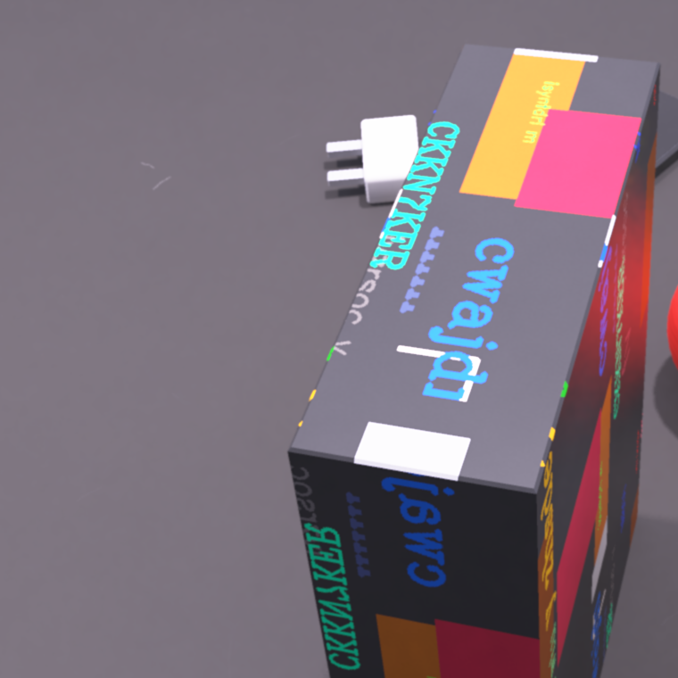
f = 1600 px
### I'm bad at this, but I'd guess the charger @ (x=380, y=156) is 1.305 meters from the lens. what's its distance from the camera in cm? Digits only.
75.1

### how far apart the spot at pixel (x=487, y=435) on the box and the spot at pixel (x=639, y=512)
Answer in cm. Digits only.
26

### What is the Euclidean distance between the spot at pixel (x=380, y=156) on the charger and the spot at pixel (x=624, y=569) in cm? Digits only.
25.1

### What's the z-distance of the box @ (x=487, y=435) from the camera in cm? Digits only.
36.6

